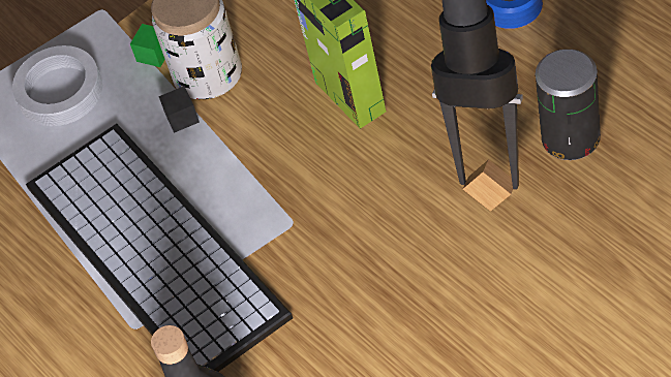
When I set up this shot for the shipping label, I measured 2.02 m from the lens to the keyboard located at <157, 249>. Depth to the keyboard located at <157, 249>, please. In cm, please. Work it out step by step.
Depth ≈ 202.0 cm (as stated)
No estimate is needed, so the answer is 202.0 cm.
